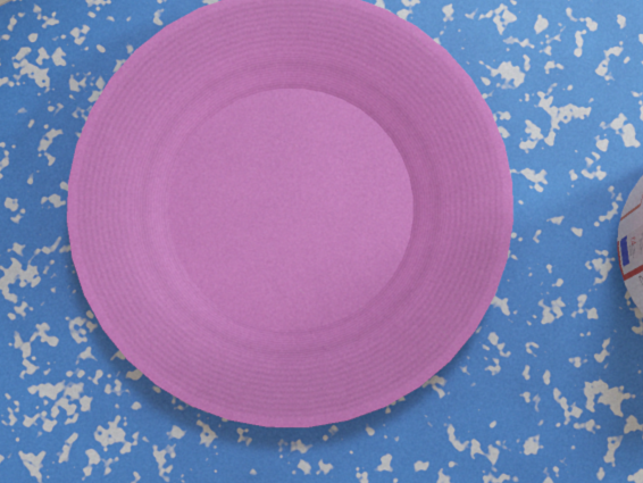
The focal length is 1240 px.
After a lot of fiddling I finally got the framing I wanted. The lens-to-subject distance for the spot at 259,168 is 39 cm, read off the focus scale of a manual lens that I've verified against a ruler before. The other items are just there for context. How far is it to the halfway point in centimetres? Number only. 19.5
